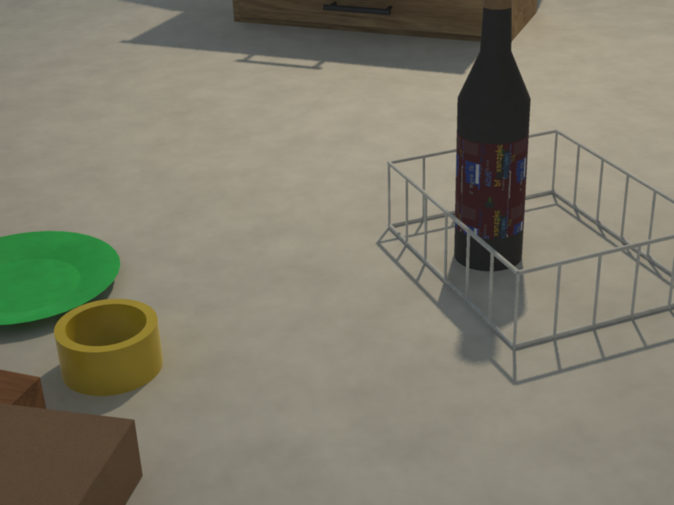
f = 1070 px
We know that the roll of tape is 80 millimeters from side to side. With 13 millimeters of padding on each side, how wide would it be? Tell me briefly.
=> It works out to 106 millimeters.
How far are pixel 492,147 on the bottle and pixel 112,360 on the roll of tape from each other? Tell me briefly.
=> Straight line: 377 millimeters.
